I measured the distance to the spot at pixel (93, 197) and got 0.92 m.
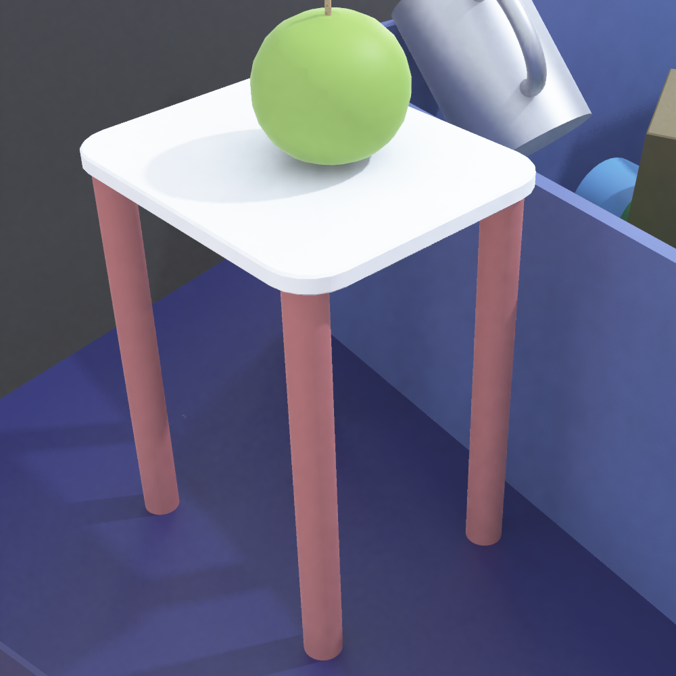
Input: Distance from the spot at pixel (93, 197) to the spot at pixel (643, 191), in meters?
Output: about 0.452 m
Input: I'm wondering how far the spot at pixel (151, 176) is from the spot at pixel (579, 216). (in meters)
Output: about 0.173 m
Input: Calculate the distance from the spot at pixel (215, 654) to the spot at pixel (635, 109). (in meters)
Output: about 0.487 m
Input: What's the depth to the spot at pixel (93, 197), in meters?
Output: 0.92 m
